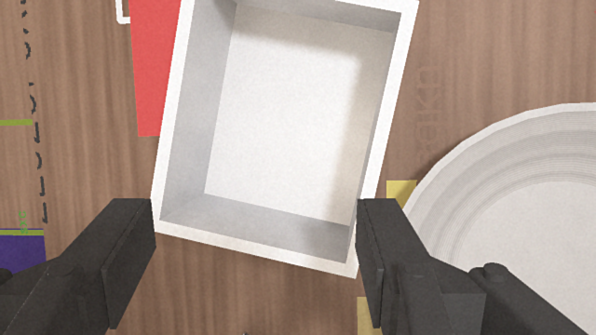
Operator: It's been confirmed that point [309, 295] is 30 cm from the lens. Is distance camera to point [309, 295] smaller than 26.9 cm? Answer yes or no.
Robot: No.
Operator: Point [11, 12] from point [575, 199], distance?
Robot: As the crow flies, point [11, 12] to point [575, 199] is 33 cm.
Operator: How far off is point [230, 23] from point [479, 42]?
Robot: Between point [479, 42] and point [230, 23], the distance is 13.1 cm.
